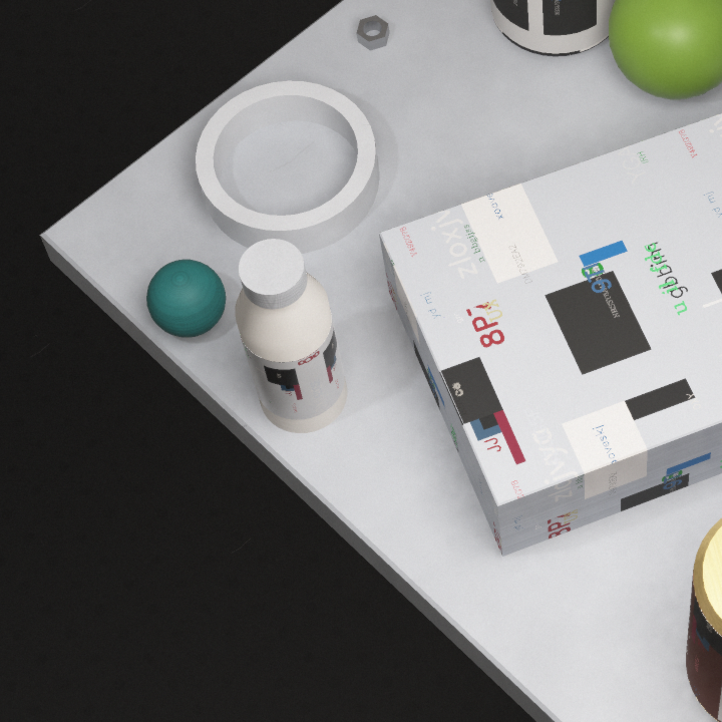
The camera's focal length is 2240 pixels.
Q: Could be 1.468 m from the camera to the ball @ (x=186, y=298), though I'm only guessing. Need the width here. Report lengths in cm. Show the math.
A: Depth ≈ 112.7 cm
Edges: (158, 270), (213, 325)
Apparent size = √((213 - 158)² + (325 - 270)²) = 78 px
Actual size = depth · apparent size / focal length = 112.7 · 78 / 2240 = 3.9 cm
